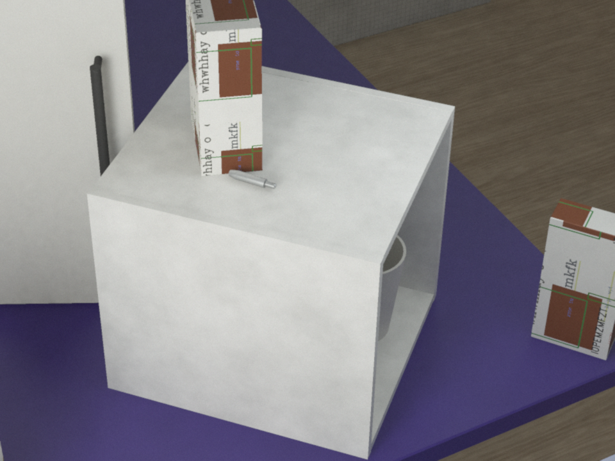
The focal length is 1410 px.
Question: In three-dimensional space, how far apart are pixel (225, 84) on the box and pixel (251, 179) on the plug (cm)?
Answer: 10 centimeters

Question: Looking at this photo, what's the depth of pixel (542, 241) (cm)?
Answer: 317 centimeters

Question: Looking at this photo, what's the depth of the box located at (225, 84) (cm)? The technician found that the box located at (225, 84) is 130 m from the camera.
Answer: I think there's been a mix-up: it looks like 131 centimeters, not 130 m.

